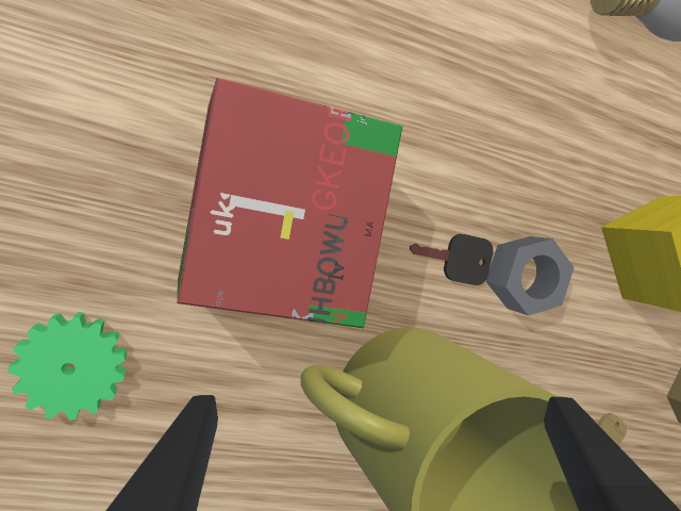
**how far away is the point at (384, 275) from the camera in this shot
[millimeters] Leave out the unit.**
290

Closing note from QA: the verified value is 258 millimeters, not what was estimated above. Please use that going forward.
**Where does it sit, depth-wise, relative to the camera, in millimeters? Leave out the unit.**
258

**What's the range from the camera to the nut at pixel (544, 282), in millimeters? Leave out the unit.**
275

